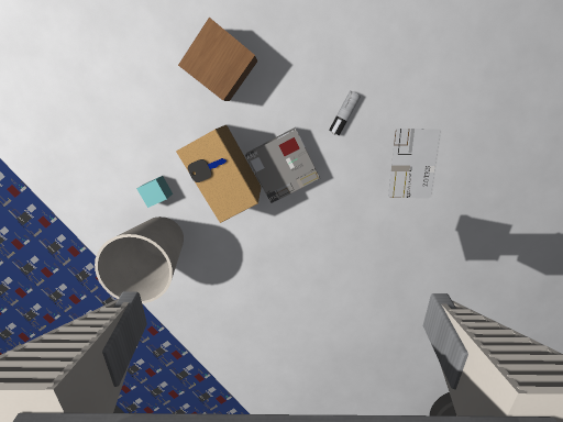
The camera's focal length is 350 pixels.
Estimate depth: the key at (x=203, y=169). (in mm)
353 millimeters
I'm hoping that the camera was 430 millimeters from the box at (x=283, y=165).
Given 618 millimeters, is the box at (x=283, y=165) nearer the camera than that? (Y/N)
Y
